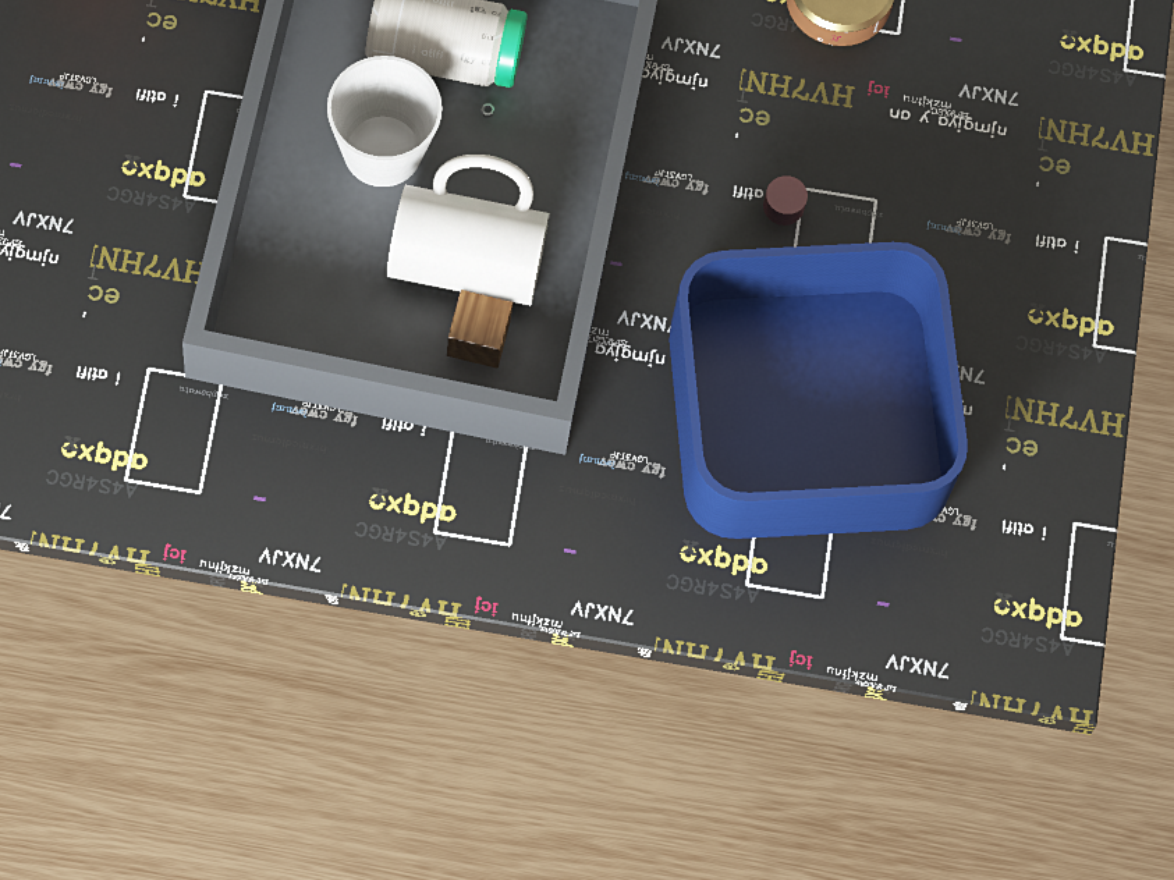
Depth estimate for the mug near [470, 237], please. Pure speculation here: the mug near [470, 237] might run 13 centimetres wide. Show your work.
Real span: about 11.4 cm
Edge pixels: (399, 208), (545, 237)
Span in the image = sqrt((545 - 399)^2 + (237 - 208)^2) = 149 px
Focal length: about 4000 px
Distance = focal length * real span / span in the image = 4000 * 11.4 / 149 = 306.0 cm
